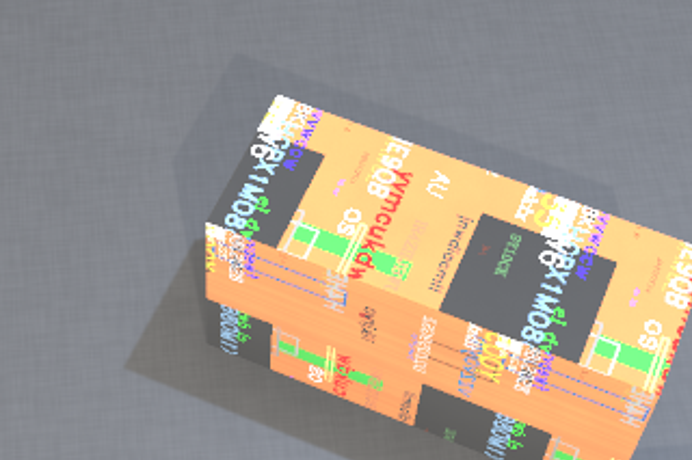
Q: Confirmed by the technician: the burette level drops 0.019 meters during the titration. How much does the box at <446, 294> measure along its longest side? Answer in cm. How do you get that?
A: Depth ≈ 57.6 cm
Endpoints: (216, 201), (664, 379)
Span in pixels = √((664 − 216)² + (379 − 201)²) = 482 px
Focal length ≈ 1670 px
Real span = depth × span in pixels / focal length = 57.6 × 482 / 1670 = 16.6 cm
